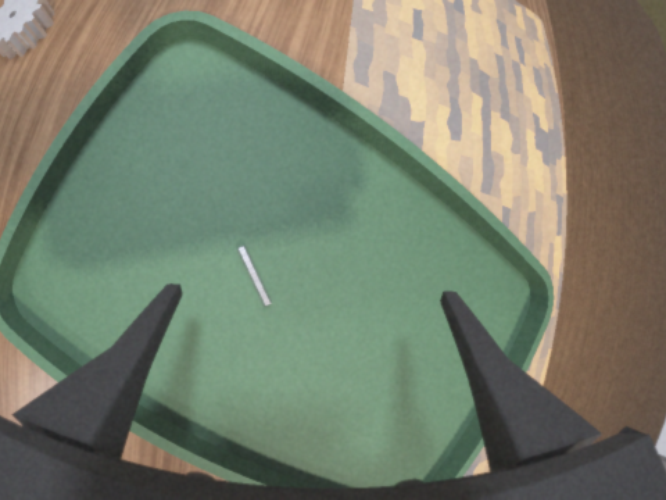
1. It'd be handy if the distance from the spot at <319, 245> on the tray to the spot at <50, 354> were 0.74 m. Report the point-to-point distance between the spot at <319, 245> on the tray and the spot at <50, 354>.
roughly 0.156 m
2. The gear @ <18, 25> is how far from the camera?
roughly 0.103 m
